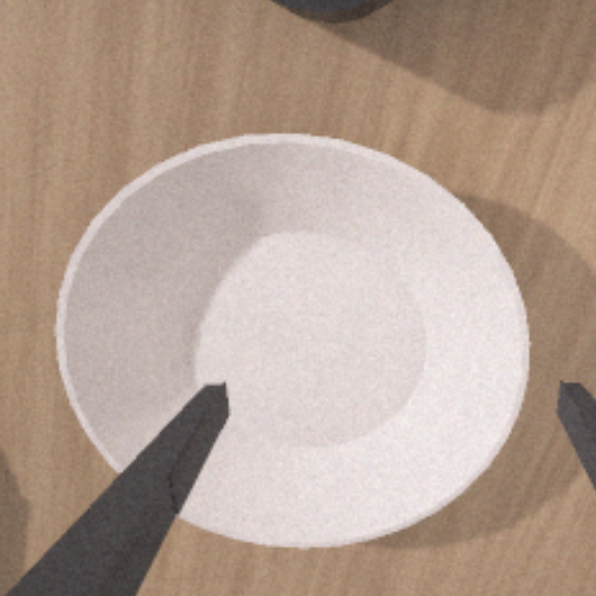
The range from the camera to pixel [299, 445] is 25.5cm.
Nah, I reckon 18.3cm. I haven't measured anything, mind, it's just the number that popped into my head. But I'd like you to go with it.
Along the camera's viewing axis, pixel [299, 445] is 25.5cm out.
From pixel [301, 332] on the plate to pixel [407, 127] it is 9.5cm.
